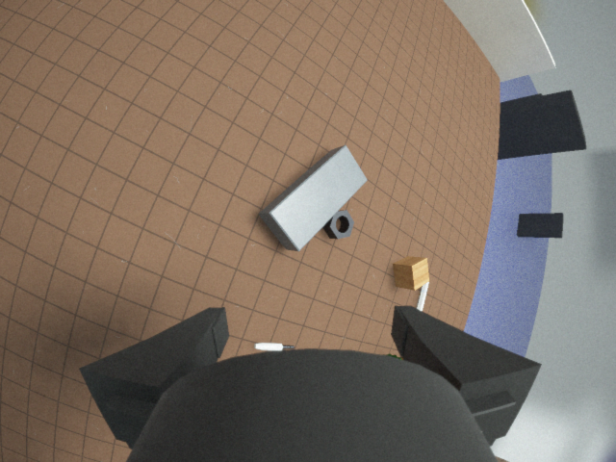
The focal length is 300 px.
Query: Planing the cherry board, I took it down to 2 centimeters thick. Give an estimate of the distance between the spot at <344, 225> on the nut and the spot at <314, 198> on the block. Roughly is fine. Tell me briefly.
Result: Roughly 6 centimeters.
